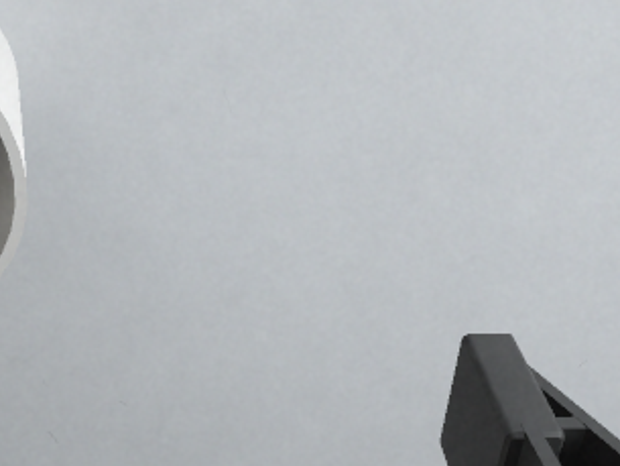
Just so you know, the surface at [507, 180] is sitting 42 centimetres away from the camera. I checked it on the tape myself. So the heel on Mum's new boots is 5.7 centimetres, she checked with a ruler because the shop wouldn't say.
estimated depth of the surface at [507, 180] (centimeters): 42
